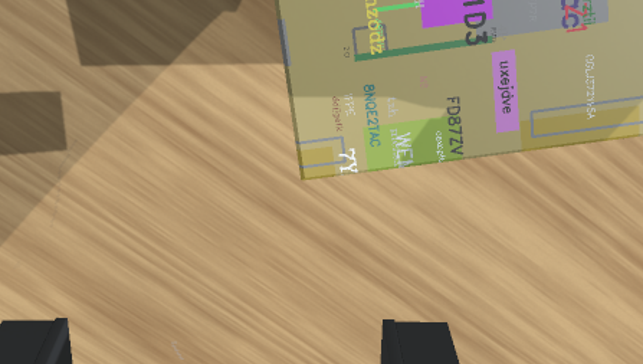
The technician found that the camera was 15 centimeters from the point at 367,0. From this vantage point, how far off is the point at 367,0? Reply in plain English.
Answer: 15 centimeters, as you mentioned.
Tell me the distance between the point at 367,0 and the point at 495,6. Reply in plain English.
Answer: It comes to 2 centimeters.
